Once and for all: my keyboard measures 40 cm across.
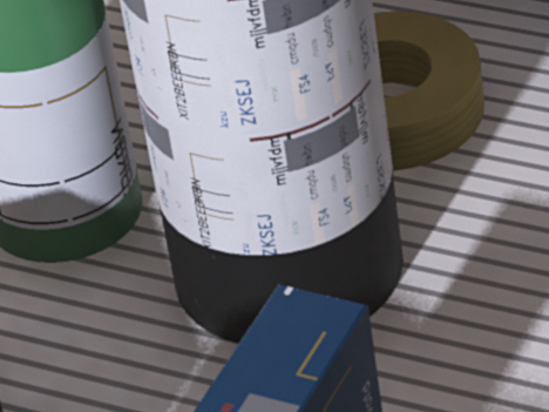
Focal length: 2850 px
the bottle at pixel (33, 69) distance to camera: 90.6 cm
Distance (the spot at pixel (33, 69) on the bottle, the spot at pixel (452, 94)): 15.2 cm
